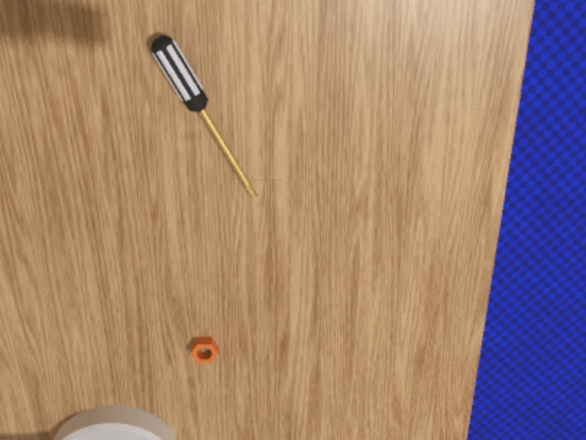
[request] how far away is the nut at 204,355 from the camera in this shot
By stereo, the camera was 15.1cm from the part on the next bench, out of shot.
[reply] 48.6cm.
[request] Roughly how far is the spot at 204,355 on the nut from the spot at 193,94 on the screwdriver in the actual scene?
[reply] 18.8cm.
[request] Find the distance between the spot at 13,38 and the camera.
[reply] 37.8cm.
